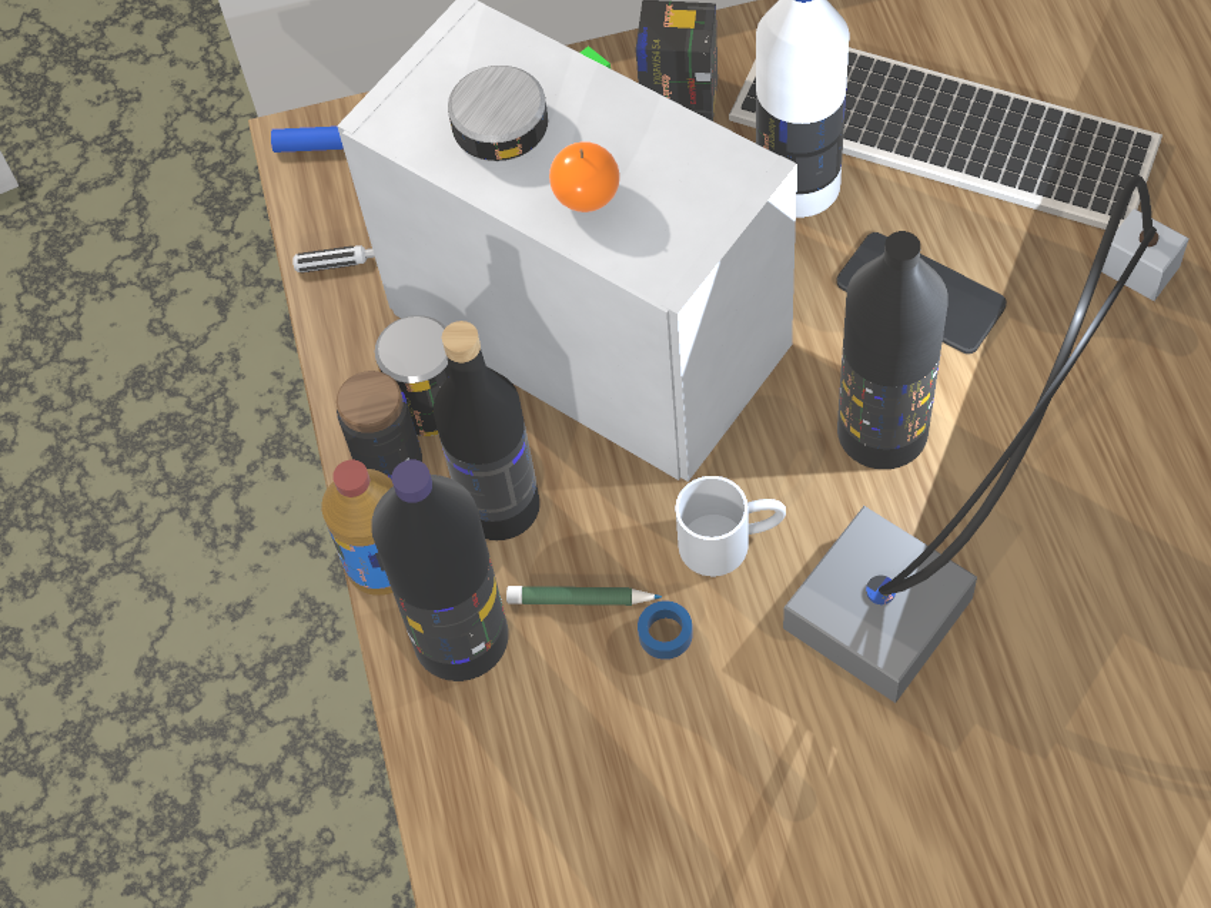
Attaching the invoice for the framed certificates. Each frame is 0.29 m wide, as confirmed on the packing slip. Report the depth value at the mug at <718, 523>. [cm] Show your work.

True span ≈ 7.9 cm
Opposite edges: (684, 487), (746, 546)
Span in pixels = √((746 − 684)² + (546 − 487)²) = 86 px
Focal length ≈ 2010 px
Depth = focal length × true span / span in pixels = 2010 × 7.9 / 86 = 184.6 cm
